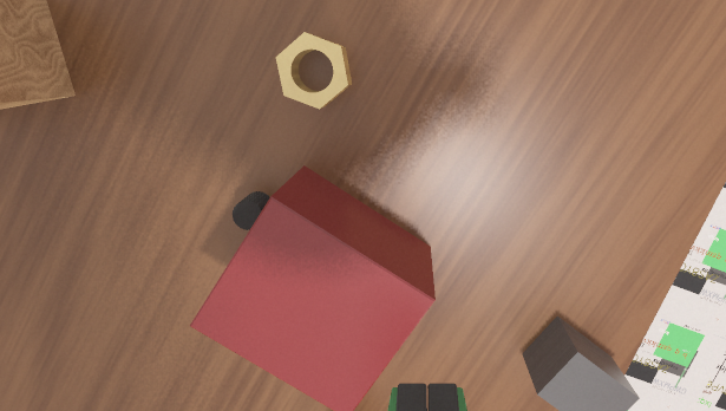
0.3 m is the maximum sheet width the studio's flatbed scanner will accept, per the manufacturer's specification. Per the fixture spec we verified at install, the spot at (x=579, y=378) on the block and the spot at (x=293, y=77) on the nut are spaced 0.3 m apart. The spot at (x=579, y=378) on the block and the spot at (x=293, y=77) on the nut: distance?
0.3 m
